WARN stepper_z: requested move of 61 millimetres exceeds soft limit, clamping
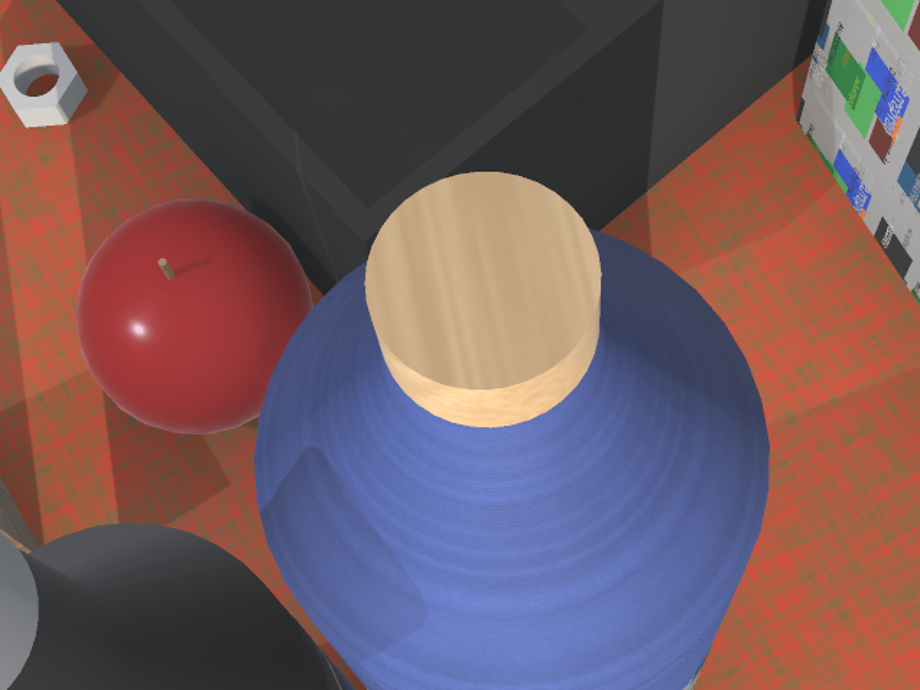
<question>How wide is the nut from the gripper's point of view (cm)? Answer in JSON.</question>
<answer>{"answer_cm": 2.5}</answer>
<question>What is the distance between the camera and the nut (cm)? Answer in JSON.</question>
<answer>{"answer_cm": 58.8}</answer>
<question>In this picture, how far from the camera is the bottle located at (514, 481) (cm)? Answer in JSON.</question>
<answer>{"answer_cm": 23.1}</answer>
